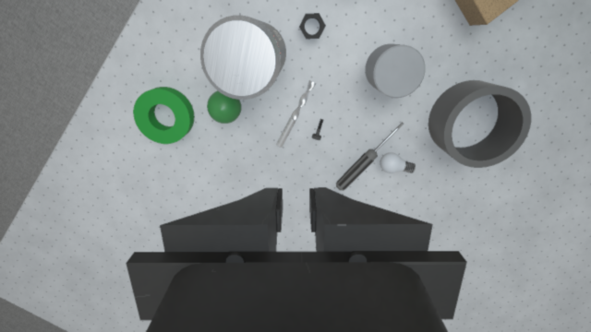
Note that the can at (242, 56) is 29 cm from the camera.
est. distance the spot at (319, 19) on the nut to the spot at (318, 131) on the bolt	14 cm
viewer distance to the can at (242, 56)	29 cm
